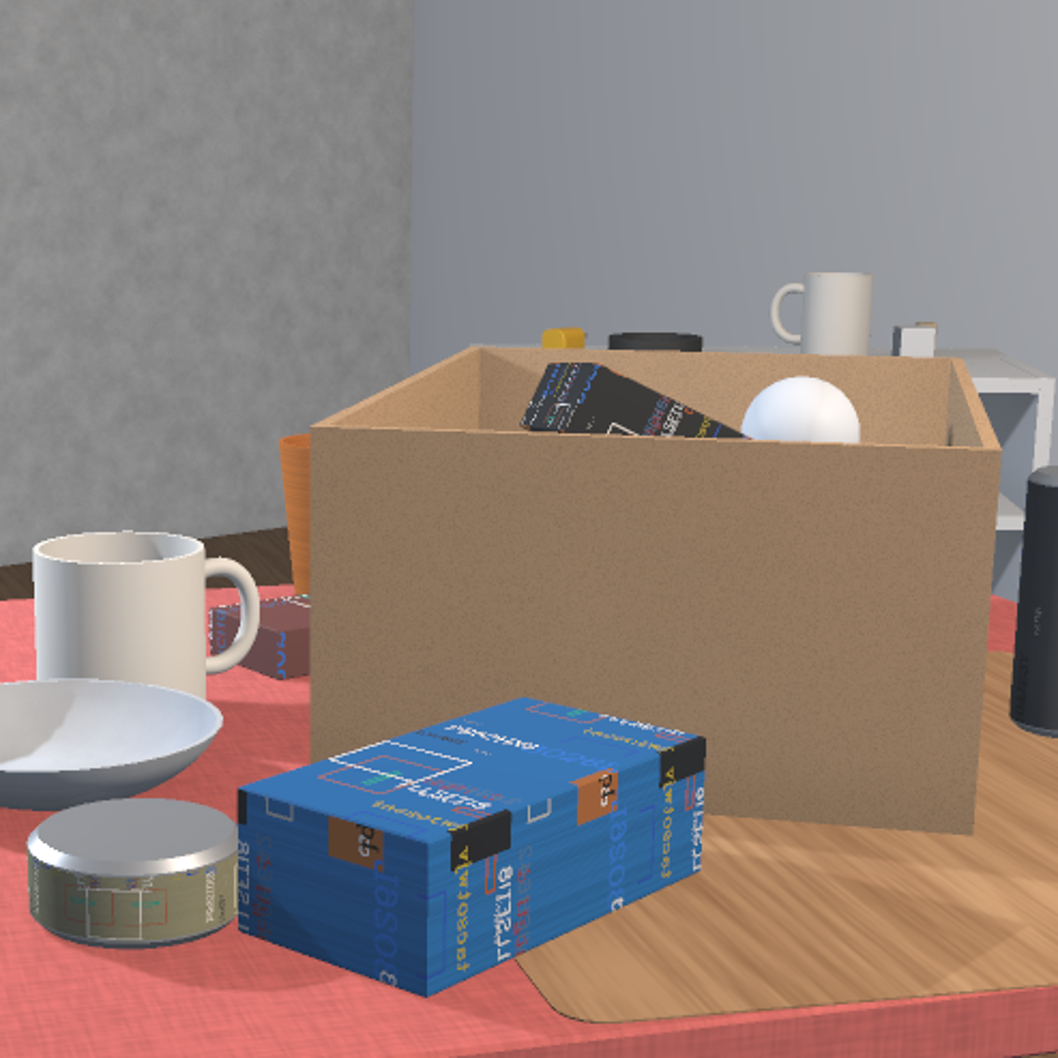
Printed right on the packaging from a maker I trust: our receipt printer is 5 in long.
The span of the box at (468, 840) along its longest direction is 8 in.
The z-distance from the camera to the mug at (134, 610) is 41 in.
